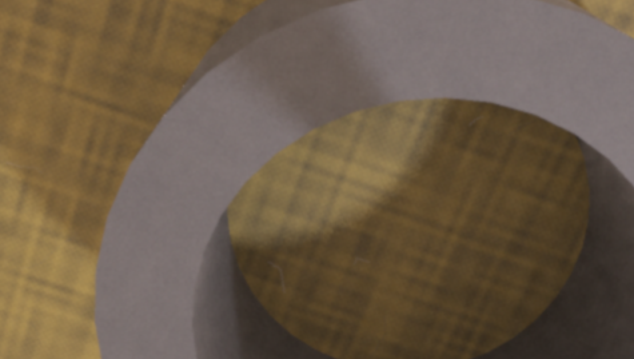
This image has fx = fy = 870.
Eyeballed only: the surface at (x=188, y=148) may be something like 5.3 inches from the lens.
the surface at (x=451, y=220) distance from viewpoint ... 7.2 inches
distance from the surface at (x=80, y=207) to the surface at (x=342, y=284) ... 2.3 inches
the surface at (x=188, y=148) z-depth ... 5.1 inches
